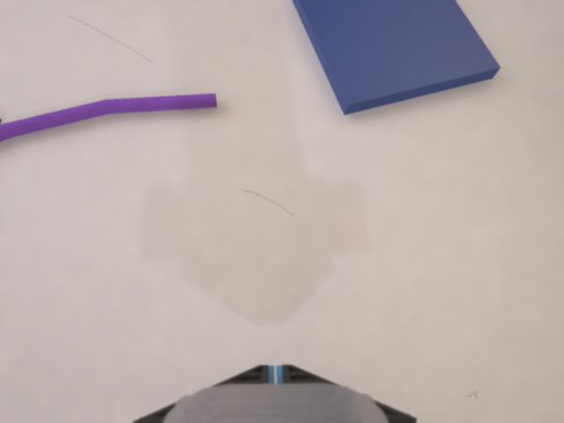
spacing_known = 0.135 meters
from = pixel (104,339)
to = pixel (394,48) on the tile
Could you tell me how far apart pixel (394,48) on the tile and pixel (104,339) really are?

0.135 meters

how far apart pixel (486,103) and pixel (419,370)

0.097 meters

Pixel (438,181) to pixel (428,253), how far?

0.025 meters

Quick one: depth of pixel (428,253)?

0.12 meters

